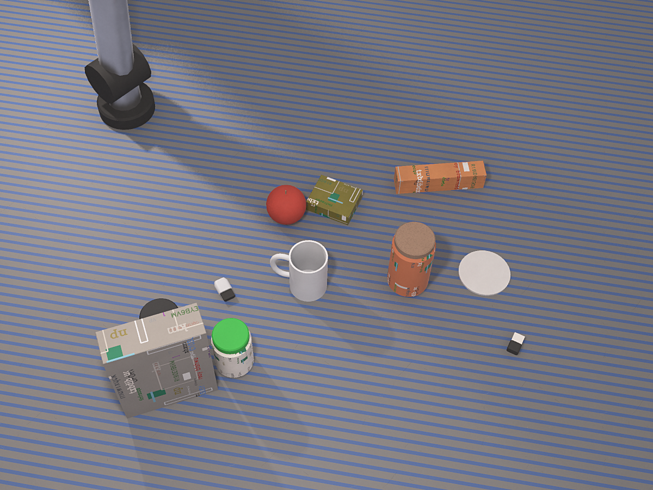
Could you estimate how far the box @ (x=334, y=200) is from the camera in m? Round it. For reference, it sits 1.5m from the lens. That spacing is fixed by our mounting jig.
1.5m
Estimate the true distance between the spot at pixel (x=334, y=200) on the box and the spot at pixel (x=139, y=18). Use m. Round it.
0.6m
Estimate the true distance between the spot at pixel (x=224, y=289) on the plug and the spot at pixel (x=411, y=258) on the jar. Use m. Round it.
0.3m
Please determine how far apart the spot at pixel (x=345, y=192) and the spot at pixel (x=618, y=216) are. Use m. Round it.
0.5m
